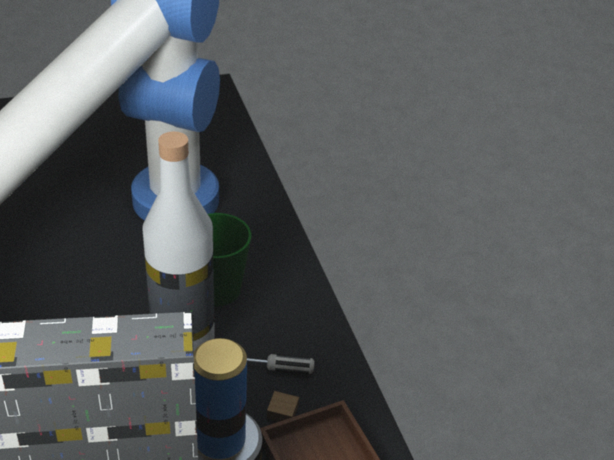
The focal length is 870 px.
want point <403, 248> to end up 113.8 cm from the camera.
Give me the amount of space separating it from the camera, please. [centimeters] 245.3
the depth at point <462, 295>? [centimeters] 231.7
